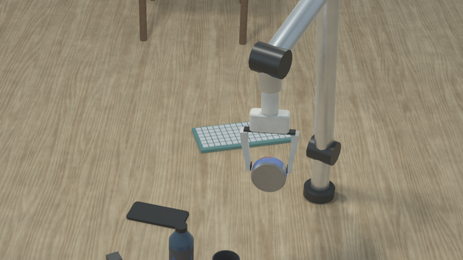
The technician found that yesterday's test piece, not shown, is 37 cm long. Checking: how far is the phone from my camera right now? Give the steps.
True size ≈ 16.0 cm
Edge pixels: (130, 209), (185, 220)
Size in the image = √((185 - 130)² + (220 - 209)²) = 56 px
Focal length ≈ 820 px
Distance from the camera = focal length × true size / size in the image = 820 × 16.0 / 56 = 234.3 cm
